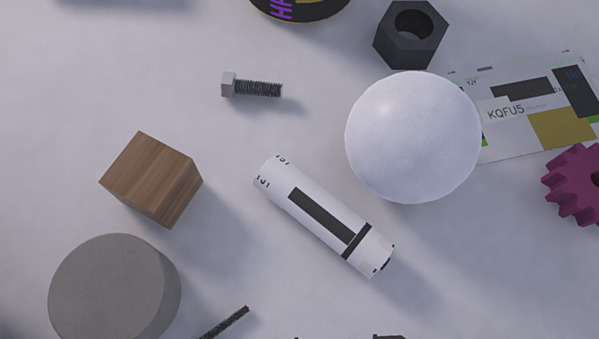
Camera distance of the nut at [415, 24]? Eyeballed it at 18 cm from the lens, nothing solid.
22.7 cm
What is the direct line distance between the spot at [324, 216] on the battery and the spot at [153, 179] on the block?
7 cm
